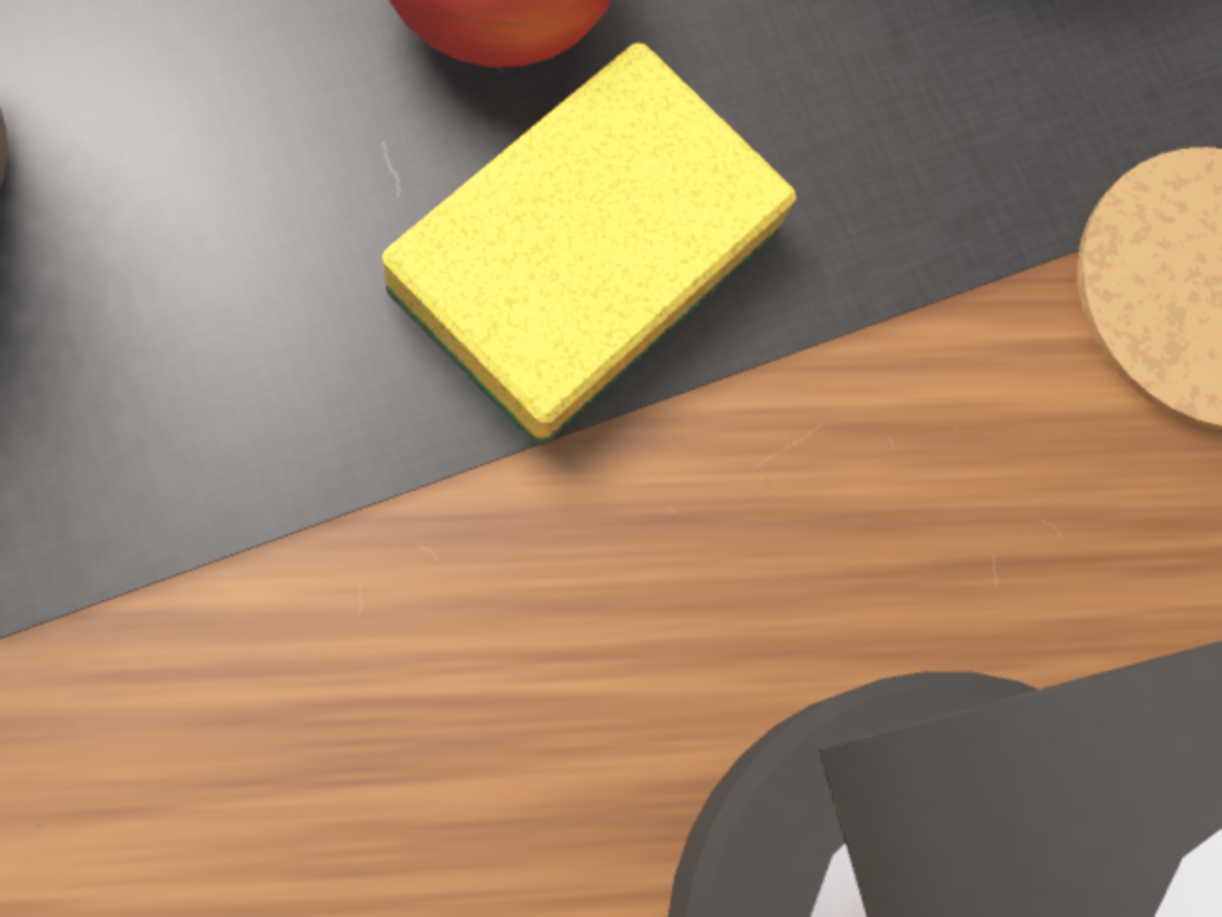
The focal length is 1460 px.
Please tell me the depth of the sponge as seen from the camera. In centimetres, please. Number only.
37.4
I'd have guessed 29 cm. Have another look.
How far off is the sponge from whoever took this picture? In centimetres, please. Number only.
37.4
